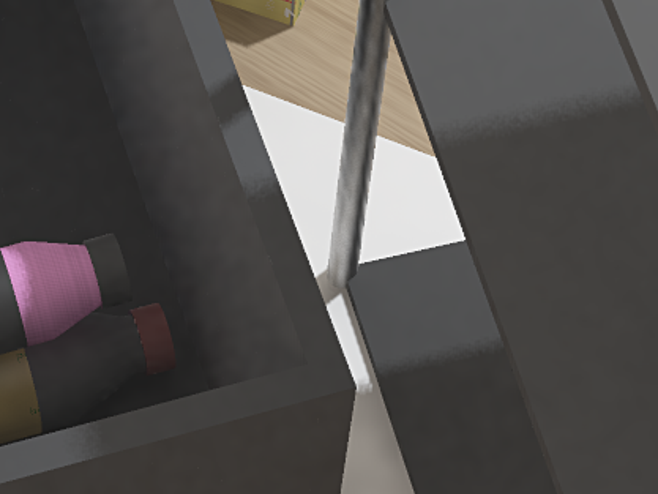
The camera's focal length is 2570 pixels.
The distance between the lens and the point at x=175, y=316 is 1164 mm.
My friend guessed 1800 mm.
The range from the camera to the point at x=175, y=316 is 1164 mm.
